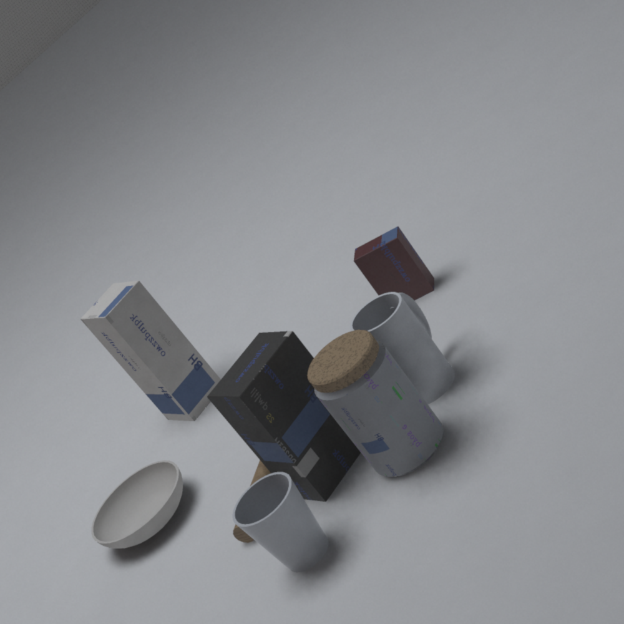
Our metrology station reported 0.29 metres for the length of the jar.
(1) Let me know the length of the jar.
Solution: 0.29 metres.
